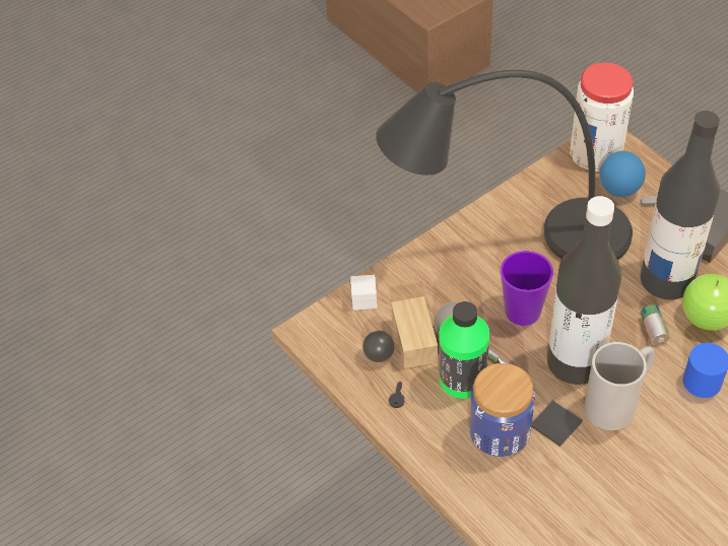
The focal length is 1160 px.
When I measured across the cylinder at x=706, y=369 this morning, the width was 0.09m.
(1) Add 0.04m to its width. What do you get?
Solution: 0.13m
